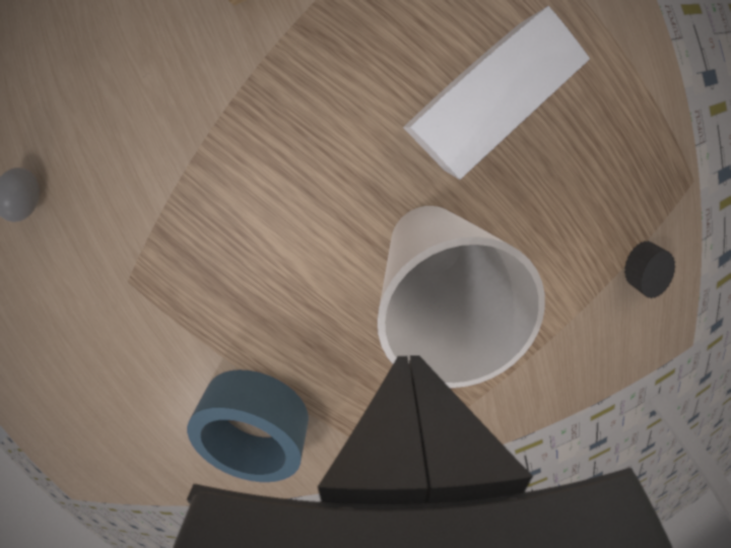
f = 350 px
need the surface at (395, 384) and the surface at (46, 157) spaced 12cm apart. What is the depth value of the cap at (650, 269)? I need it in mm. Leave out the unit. 212
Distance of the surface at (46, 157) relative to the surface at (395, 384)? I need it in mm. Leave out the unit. 334
